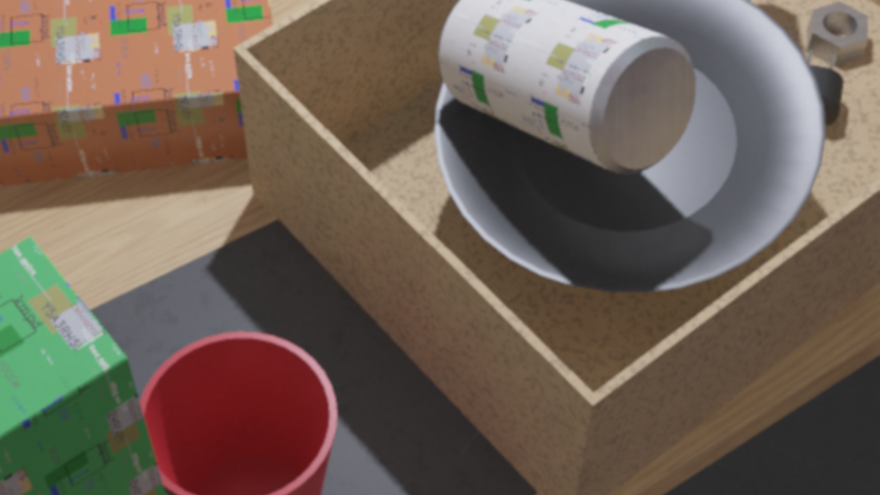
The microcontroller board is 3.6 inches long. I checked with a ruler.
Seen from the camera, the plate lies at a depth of 31.1 inches.
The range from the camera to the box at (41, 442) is 22.3 inches.
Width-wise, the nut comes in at 1.3 inches.
